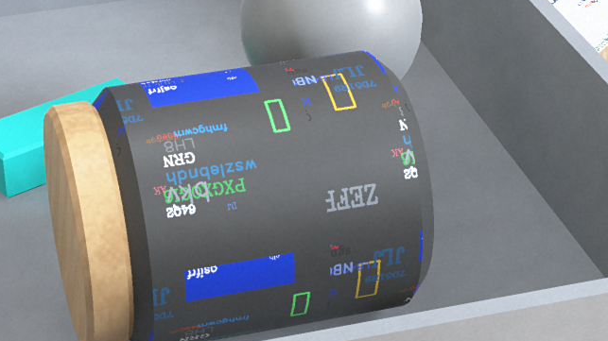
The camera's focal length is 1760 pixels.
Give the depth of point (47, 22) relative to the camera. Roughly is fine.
about 80 centimetres
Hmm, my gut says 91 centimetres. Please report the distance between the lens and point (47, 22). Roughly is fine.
about 80 centimetres
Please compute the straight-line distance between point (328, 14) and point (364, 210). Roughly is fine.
about 9 centimetres
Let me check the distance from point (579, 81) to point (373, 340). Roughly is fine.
about 18 centimetres
